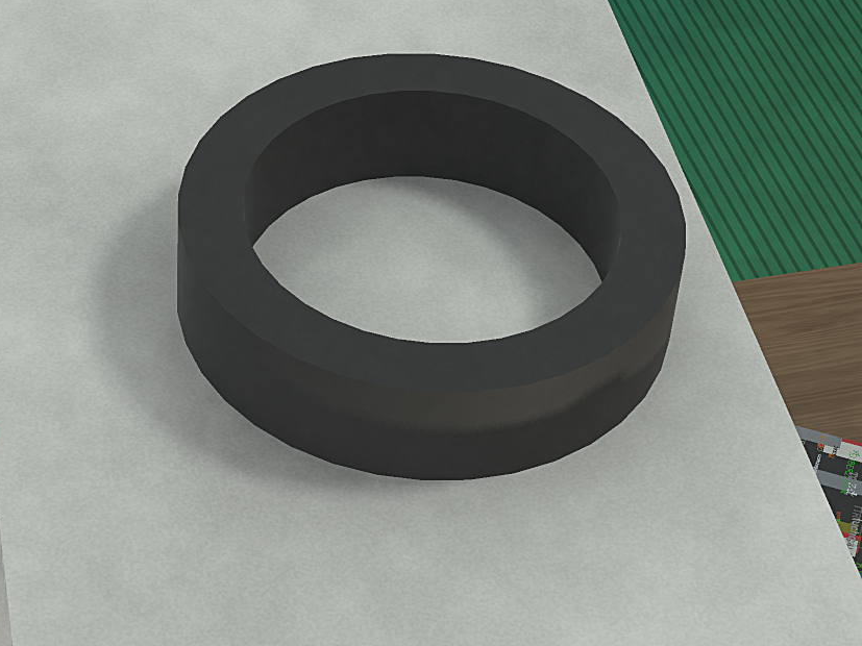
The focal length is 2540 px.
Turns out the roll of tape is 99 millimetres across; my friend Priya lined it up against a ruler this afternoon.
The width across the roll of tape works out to 99 millimetres.
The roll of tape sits 470 millimetres from the camera.
